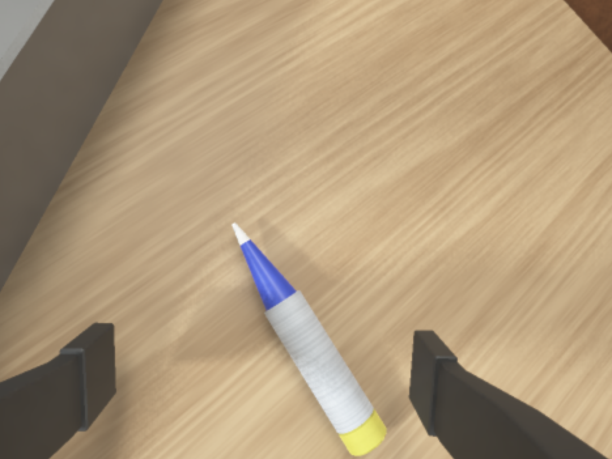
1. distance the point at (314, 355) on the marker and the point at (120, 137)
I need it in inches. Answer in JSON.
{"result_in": 4.8}
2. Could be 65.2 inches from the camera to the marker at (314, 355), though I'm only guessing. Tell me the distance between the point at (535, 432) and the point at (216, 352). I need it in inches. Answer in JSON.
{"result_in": 4.6}
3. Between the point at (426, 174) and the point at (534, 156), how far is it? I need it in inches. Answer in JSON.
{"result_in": 2.6}
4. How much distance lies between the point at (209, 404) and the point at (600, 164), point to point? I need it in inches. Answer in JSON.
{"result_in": 9.5}
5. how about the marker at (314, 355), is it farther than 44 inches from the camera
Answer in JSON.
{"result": false}
